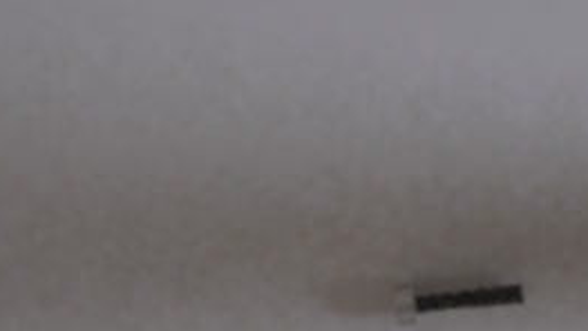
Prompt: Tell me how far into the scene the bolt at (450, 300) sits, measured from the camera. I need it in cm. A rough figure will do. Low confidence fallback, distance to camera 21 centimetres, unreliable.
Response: roughly 19 centimetres

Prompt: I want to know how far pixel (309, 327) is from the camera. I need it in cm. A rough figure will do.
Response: roughly 20 centimetres

